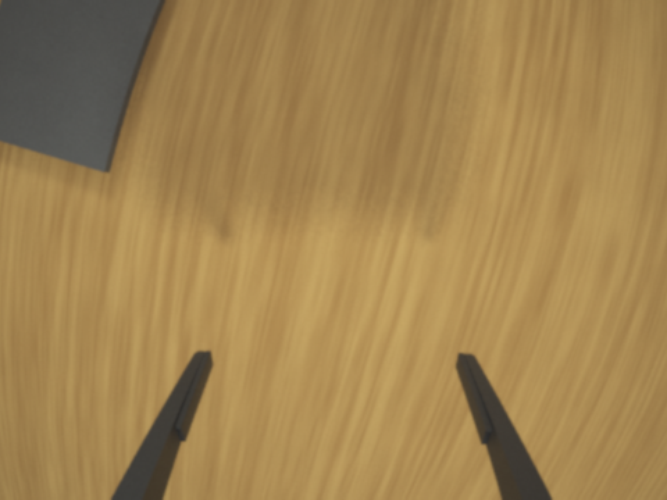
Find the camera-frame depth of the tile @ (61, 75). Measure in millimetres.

130mm

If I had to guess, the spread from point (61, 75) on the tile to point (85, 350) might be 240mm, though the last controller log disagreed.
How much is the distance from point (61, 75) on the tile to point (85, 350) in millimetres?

110mm

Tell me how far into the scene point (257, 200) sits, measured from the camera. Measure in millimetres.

143mm

